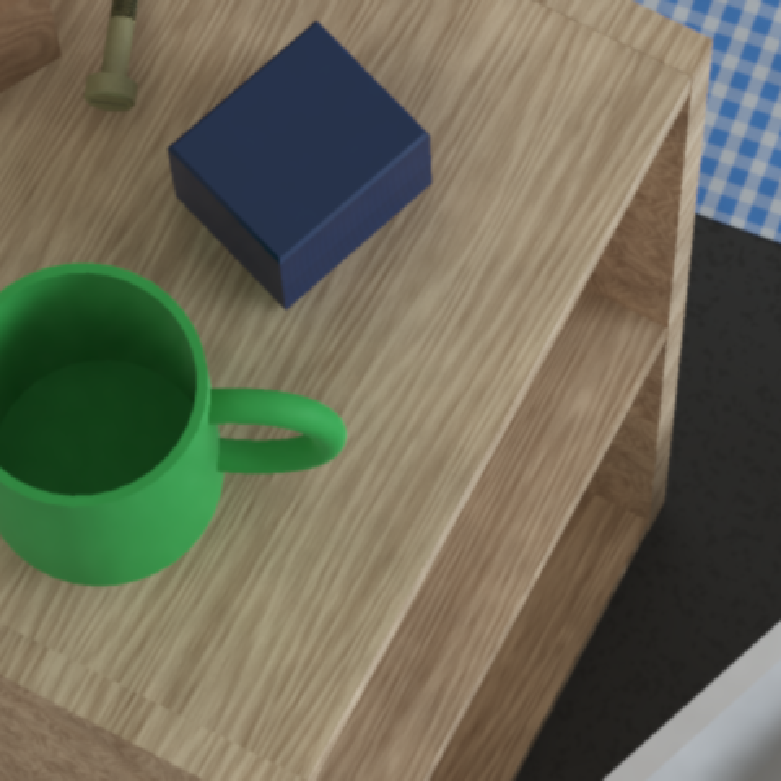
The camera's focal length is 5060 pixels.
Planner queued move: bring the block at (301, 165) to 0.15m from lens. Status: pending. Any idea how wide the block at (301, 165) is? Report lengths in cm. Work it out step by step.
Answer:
Distance from the camera ≈ 144.7 cm
Edges: (216, 237), (385, 91)
Apparent size = sqrt((385 - 216)^2 + (237 - 91)^2) = 223 px
Real size = distance from the camera * apparent size / focal length = 144.7 * 223 / 5060 = 6.4 cm
